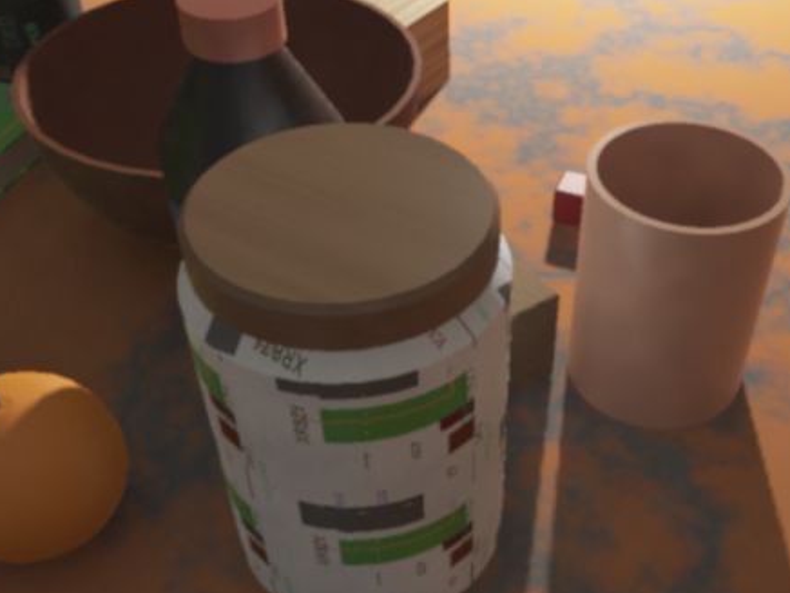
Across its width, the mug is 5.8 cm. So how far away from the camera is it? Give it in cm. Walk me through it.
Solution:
Actual span = 5.8 cm, as given
Opposite edges: (576, 263), (767, 284)
Apparent span = sqrt((767 - 576)^2 + (284 - 263)^2) = 192 px
Focal length: about 1020 px
Depth = focal length * actual span / apparent span = 1020 * 5.8 / 192 = 30.8 cm
